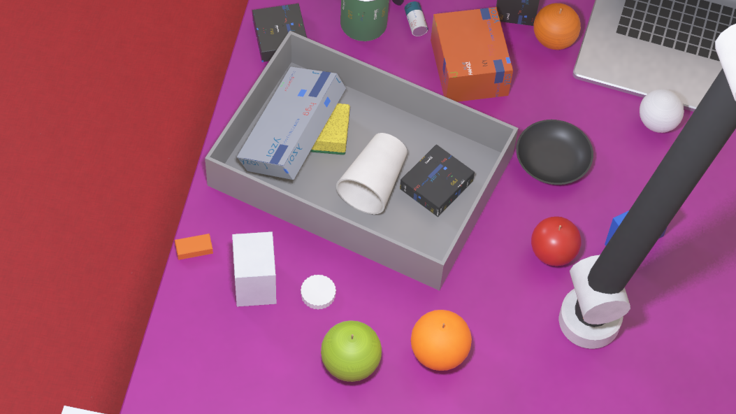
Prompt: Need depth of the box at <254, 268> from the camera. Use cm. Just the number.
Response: 224

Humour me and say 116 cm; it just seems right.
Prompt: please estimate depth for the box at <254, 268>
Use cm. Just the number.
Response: 224

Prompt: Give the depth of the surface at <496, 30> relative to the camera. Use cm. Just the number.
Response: 249

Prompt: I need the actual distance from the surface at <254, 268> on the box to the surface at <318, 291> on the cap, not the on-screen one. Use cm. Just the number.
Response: 12

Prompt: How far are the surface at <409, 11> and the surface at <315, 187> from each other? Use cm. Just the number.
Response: 35

